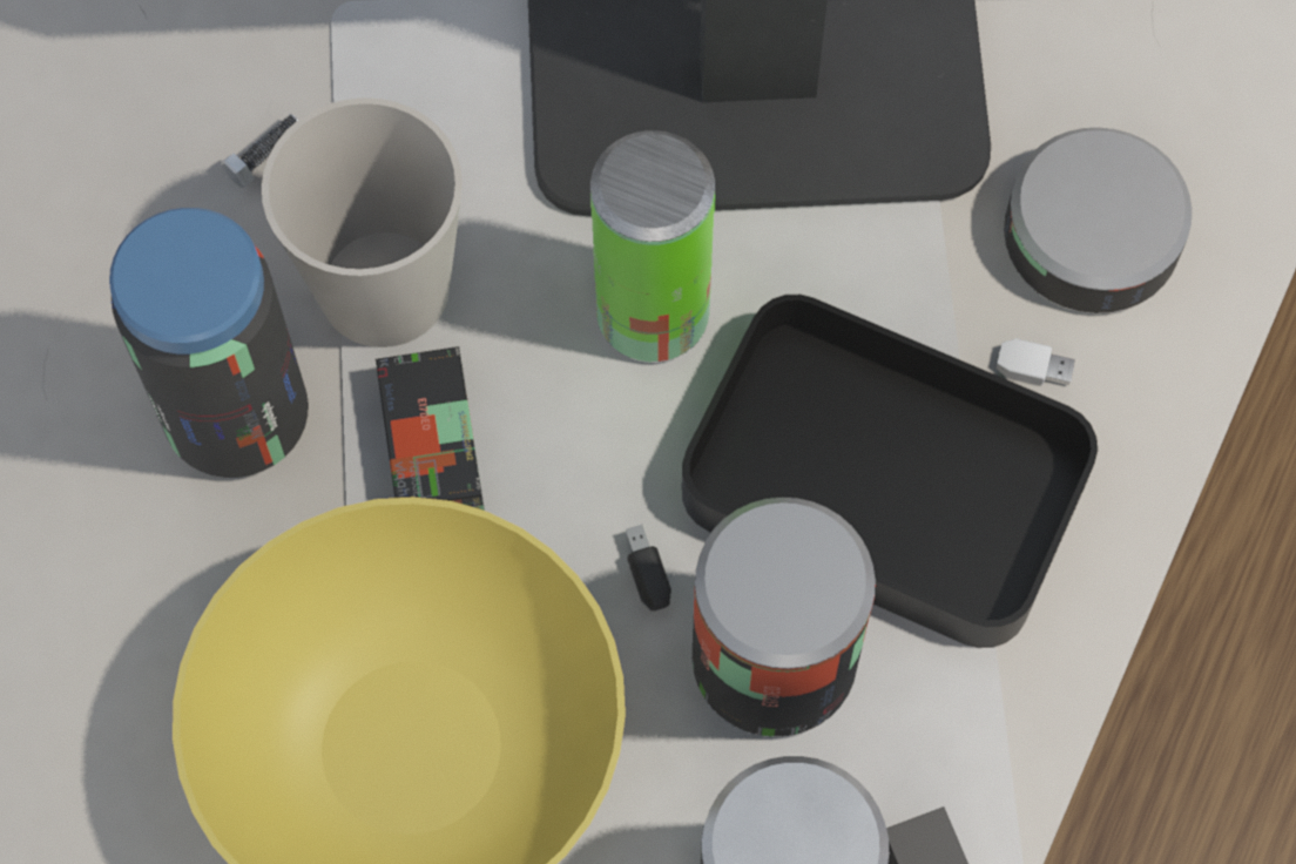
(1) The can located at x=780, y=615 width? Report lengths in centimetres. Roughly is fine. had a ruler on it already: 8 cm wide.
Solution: 8 cm
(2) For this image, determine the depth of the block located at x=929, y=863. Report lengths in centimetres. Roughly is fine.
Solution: approx. 128 cm
